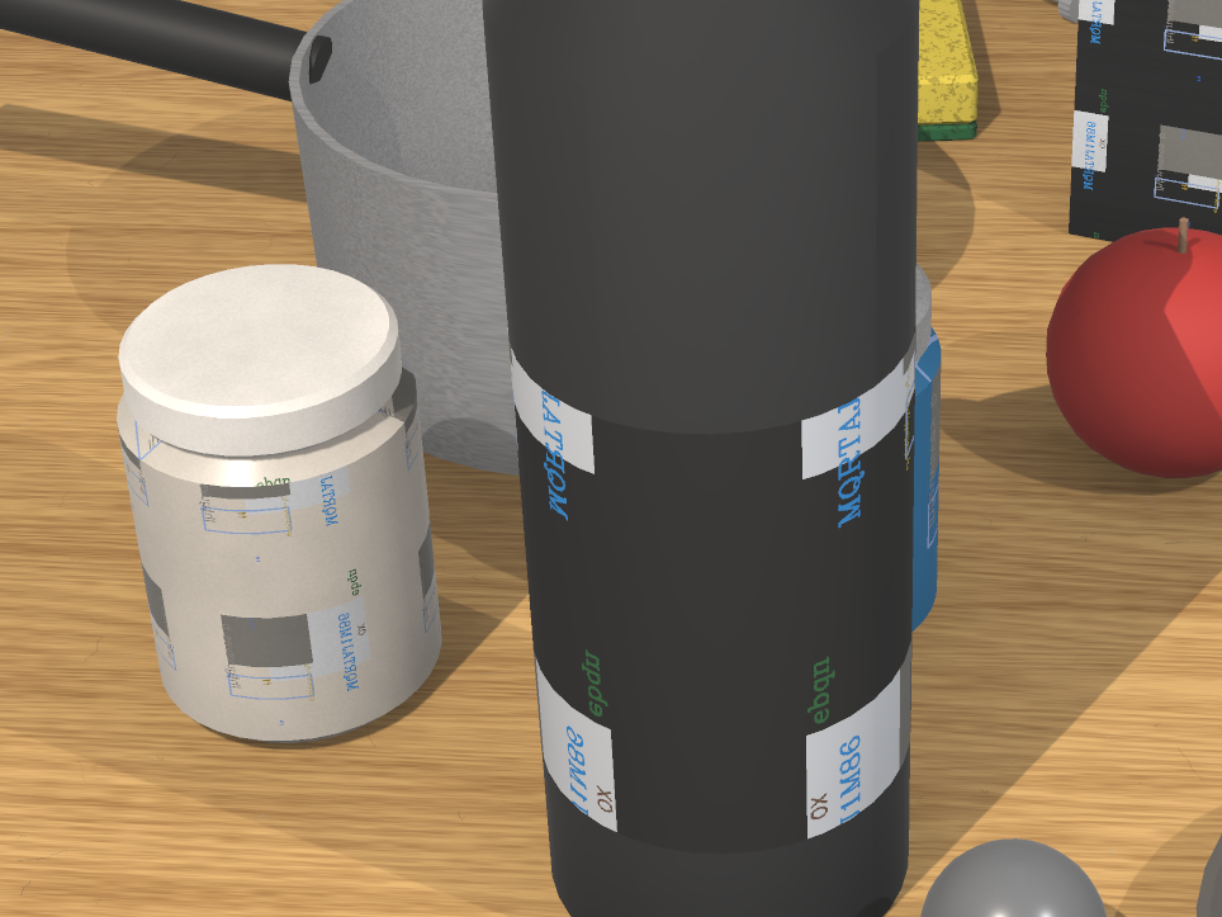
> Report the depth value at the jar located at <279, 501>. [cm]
69.1 centimeters
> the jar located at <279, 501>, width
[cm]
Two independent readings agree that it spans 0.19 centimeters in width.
Roughly 7.2 centimeters. The 0.19 centimeters figure must have the wrong number or unit.
